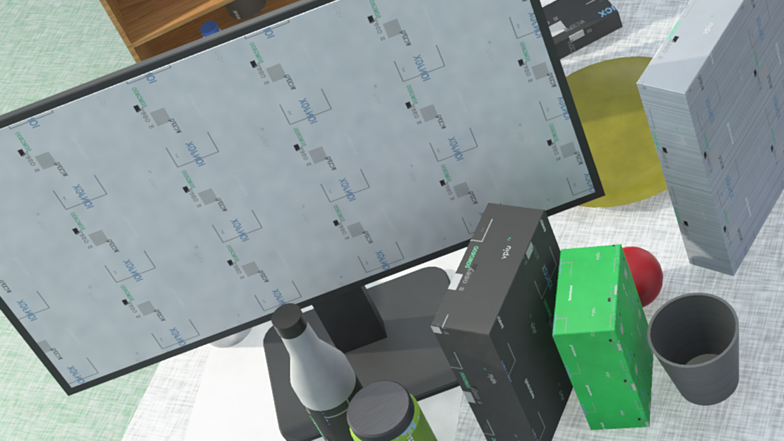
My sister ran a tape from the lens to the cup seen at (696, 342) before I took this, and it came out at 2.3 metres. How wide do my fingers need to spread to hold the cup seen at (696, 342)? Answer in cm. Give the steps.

Distance from the camera ~ 230.0 cm (from the question)
Endpoints: (652, 350), (738, 348)
Apparent size = sqrt((738 - 652)**2 + (350 - 348)**2) = 86 px
Focal length ~ 1710 px
True size = distance from the camera * apparent size / focal length = 230.0 * 86 / 1710 = 11.6 cm
